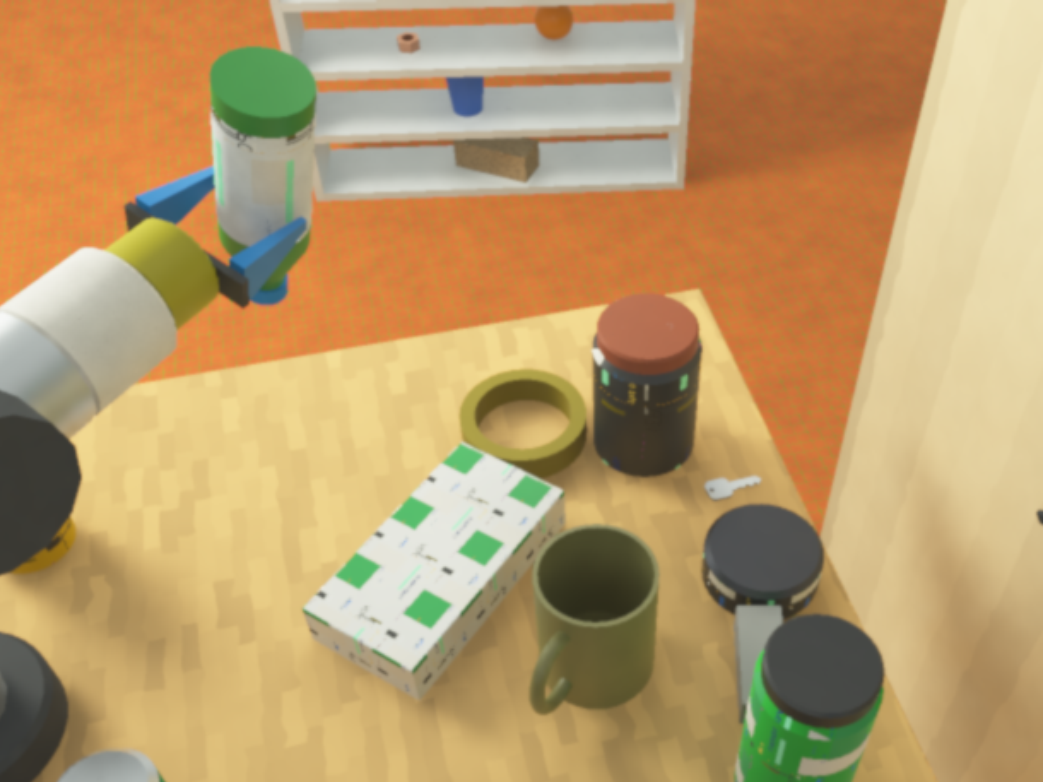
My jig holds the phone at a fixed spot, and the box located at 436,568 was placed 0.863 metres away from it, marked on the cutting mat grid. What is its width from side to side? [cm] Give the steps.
Depth = 86.3 cm (your figure)
Endpoints: (387, 522), (492, 610)
Size in pixels = sqrt((492 - 387)**2 + (610 - 522)**2) = 137 px
Focal length ~ 1130 px
Physical size = depth * size in pixels / focal length = 86.3 * 137 / 1130 = 10.5 cm
